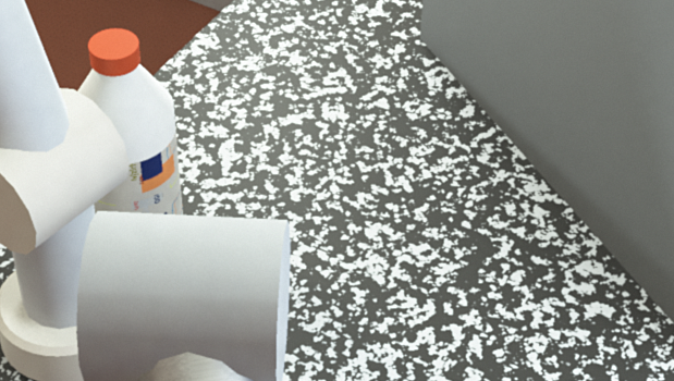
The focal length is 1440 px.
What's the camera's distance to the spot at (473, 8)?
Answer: 104.5 centimeters
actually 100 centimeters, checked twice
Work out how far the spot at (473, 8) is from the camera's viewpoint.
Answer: 100 centimeters
